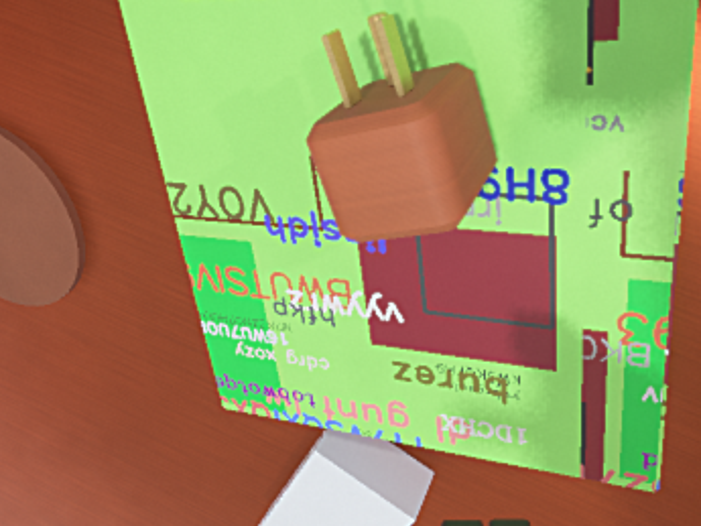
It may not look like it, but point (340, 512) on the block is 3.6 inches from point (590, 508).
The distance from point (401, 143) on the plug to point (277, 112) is 2.4 inches.
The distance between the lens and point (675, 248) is 6.4 inches.
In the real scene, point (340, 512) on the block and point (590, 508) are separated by 3.6 inches, point to point.
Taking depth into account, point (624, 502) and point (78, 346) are 9.3 inches apart.
